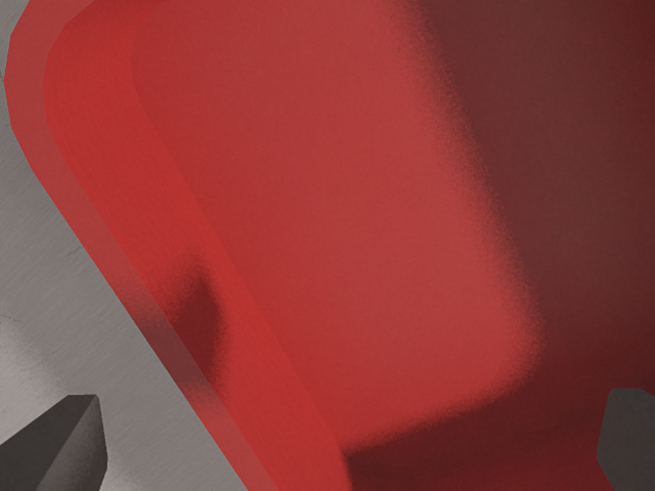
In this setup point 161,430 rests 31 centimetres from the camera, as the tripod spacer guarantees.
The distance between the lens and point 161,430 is 31 centimetres.
